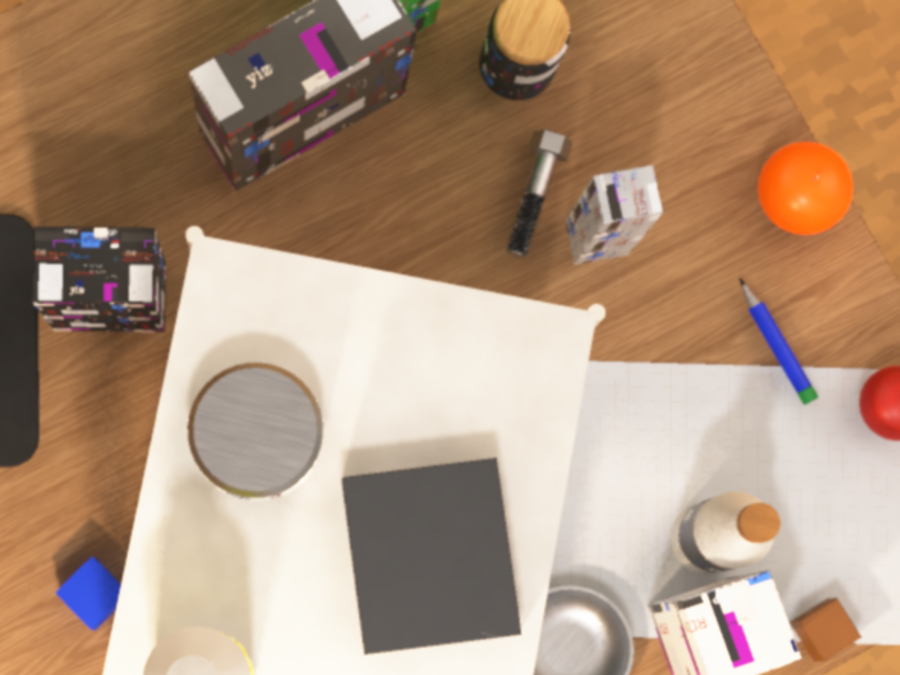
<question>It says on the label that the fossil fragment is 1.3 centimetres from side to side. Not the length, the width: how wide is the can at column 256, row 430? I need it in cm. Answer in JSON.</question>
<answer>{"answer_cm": 8}</answer>
